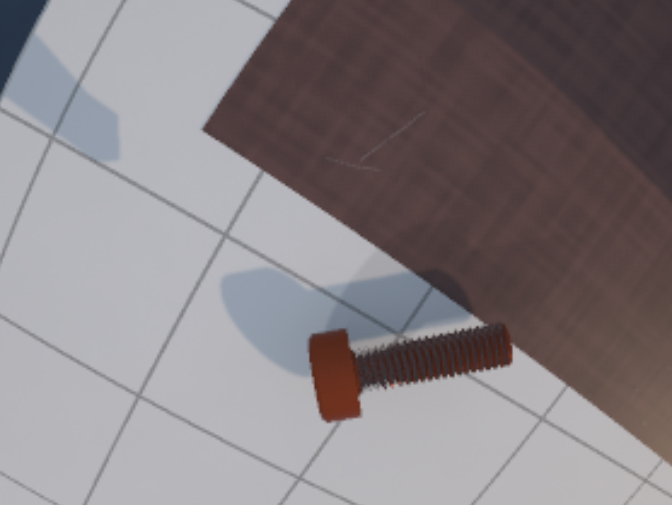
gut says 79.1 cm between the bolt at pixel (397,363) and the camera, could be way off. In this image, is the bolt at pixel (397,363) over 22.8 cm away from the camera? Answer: no
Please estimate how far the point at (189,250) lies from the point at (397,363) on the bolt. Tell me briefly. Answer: Looks like 6 cm.
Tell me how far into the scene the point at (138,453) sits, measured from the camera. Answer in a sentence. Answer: Its depth is about 16.2 cm.
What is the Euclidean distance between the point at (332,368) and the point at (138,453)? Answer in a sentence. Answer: That's roughly 7.1 cm.
